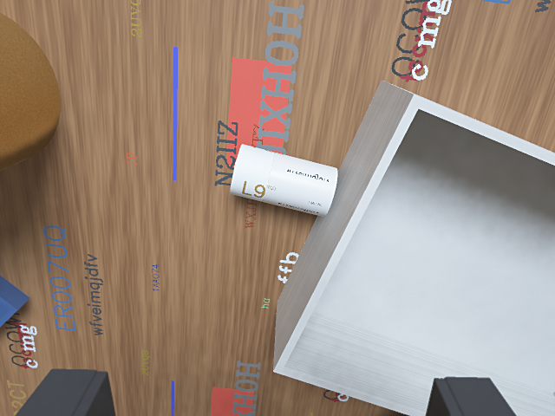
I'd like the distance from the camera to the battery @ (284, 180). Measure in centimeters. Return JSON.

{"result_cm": 19.2}

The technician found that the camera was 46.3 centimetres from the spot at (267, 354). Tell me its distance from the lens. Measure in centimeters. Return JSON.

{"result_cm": 46.3}

